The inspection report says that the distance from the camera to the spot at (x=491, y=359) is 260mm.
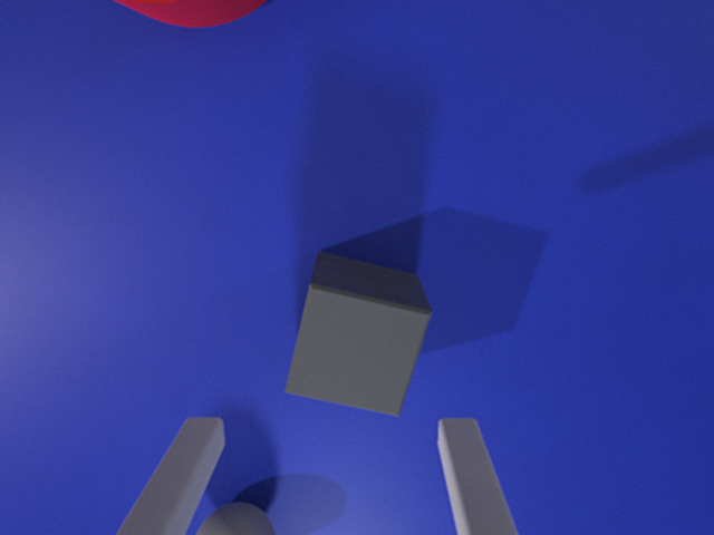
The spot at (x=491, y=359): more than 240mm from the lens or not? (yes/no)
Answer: yes
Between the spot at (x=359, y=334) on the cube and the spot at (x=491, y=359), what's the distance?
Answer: approx. 93mm
